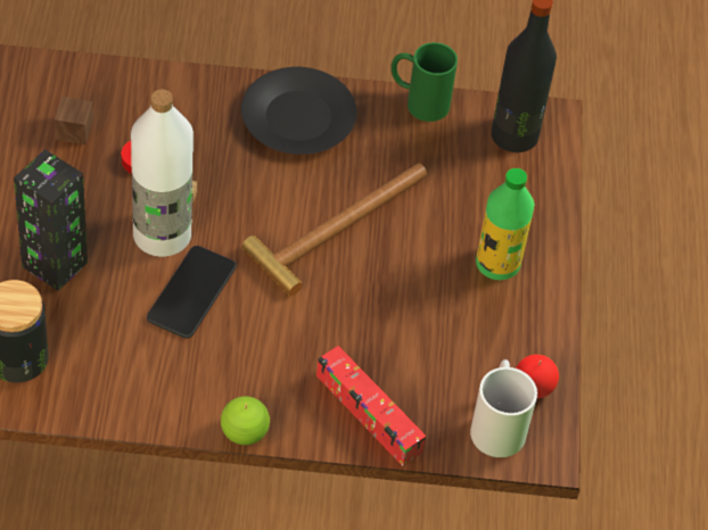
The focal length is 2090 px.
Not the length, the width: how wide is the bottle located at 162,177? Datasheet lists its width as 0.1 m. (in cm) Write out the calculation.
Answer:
Real span ≈ 10.0 cm (given)
Answer: 10.0 cm
